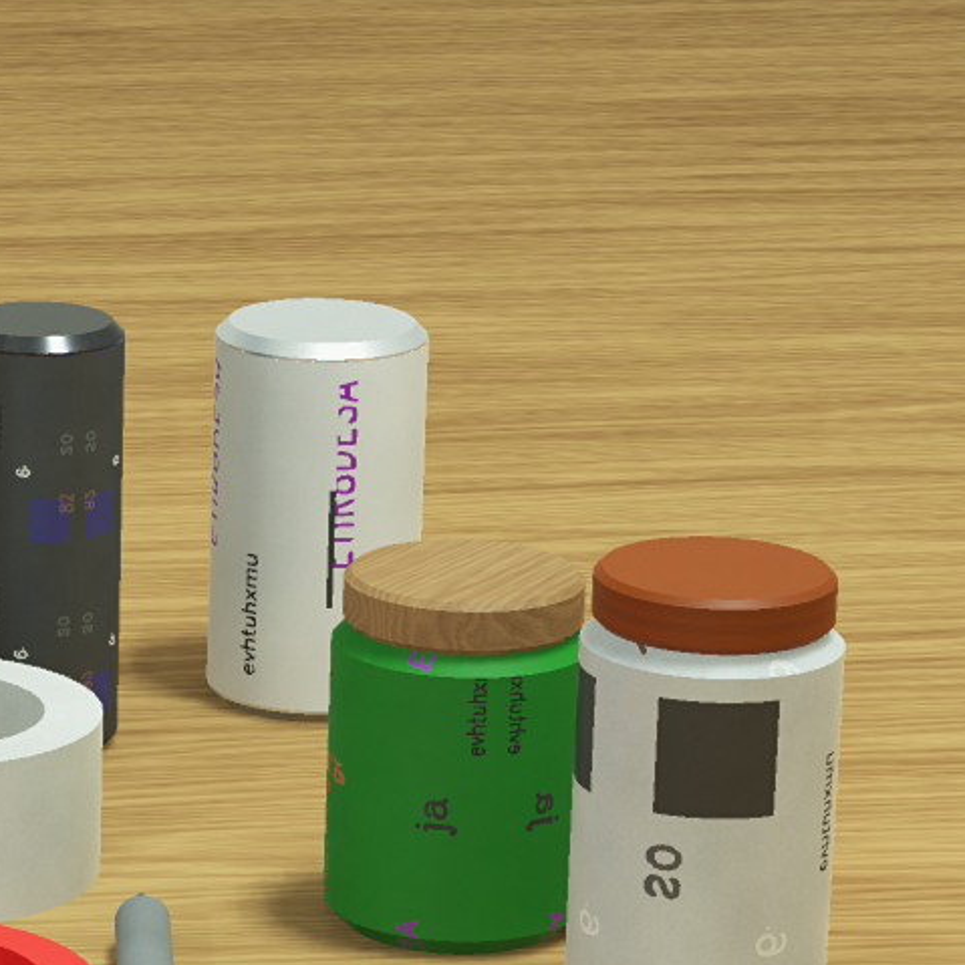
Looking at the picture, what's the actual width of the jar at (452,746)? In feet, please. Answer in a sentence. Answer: I'd say 0.2ft.
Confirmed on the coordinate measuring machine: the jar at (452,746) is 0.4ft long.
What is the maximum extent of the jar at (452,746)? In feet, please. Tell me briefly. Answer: 0.4ft.
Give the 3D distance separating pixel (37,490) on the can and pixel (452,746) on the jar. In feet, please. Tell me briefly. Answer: Straight line: 0.7ft.
